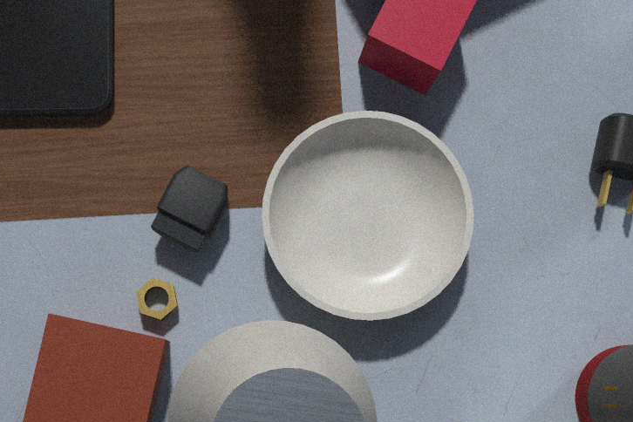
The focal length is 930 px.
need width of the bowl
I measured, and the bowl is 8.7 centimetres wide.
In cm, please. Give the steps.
Actual size = 8.7 cm (your figure)
No estimate is needed, so the answer is 8.7 cm.
